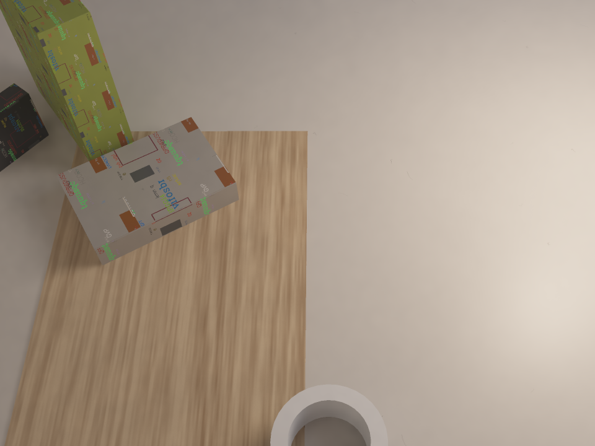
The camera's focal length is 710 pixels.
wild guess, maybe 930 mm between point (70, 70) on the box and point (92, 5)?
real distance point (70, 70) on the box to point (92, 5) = 345 mm
